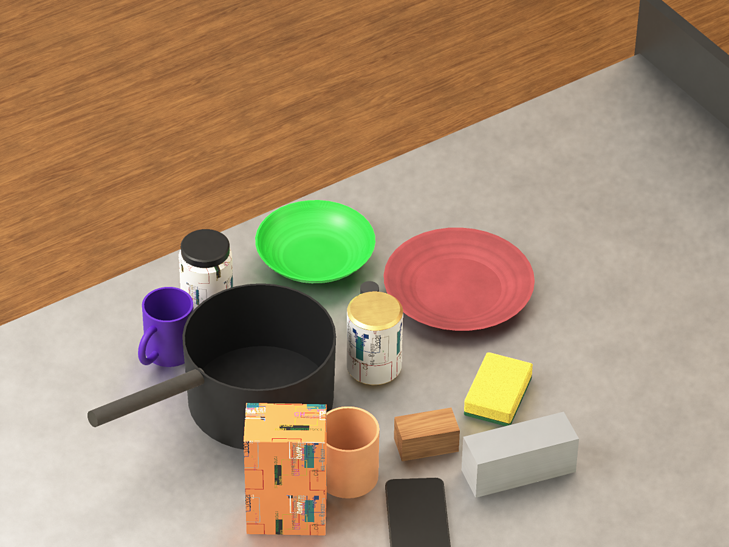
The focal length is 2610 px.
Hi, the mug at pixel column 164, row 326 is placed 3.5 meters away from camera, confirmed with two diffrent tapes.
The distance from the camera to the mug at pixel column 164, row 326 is 3.5 meters.
